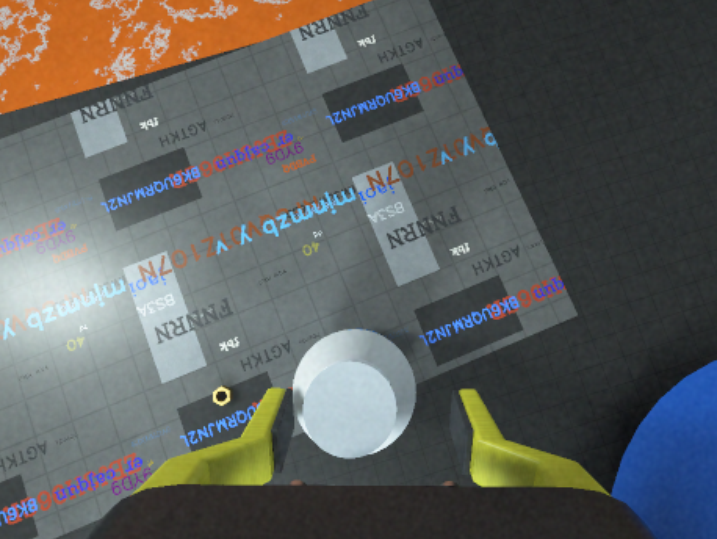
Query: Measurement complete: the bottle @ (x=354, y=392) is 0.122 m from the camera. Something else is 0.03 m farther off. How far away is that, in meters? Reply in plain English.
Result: It works out to 0.152 m.
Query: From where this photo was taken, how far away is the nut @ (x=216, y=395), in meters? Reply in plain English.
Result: The nut @ (x=216, y=395) sits 0.226 m from the camera.
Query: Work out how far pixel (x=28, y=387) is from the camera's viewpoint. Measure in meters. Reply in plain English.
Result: The camera sees pixel (x=28, y=387) at a depth of 0.234 m.
